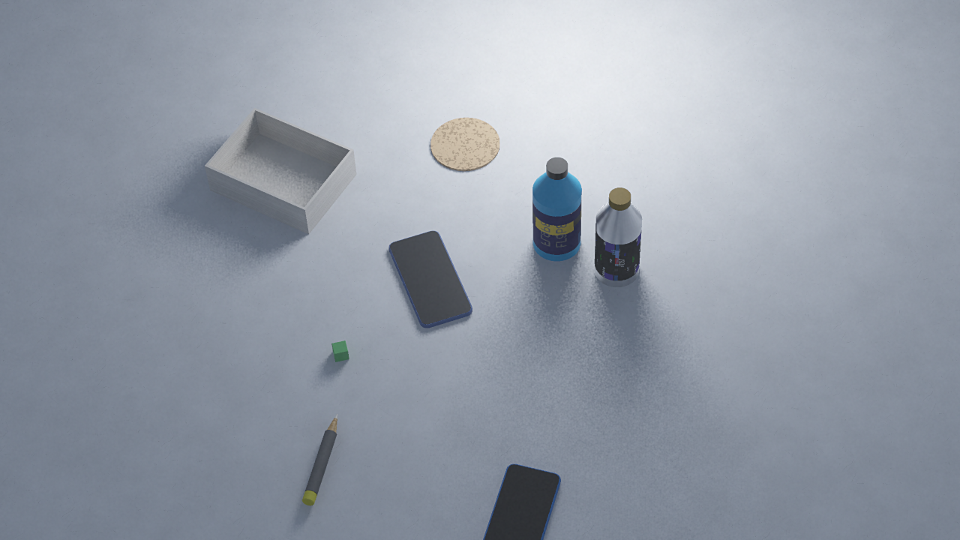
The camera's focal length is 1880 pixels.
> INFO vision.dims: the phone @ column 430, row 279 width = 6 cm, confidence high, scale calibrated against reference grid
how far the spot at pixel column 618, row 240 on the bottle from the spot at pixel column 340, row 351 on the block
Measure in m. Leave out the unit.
0.32
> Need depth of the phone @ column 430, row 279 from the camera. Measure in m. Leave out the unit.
2.08
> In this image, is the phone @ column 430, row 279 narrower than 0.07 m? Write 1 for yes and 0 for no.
1
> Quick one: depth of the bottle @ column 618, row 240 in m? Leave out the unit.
2.01
